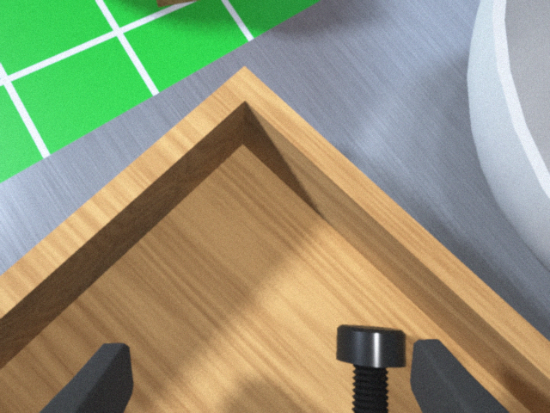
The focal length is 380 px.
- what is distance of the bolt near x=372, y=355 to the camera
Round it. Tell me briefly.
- The bolt near x=372, y=355 sits 4 in from the camera.
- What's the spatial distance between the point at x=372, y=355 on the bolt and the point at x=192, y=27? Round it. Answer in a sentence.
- The vector from the point at x=372, y=355 on the bolt to the point at x=192, y=27 has a length of 5 in.
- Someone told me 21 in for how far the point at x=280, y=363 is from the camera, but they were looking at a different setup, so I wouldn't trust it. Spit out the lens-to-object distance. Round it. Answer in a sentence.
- Along the camera's viewing axis, the point at x=280, y=363 is 4 in out.
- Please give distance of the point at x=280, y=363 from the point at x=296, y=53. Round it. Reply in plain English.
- Straight-line distance, the point at x=280, y=363 to the point at x=296, y=53: 4 in.
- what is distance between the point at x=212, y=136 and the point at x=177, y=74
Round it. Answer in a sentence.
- As the crow flies, the point at x=212, y=136 to the point at x=177, y=74 is 2 in.
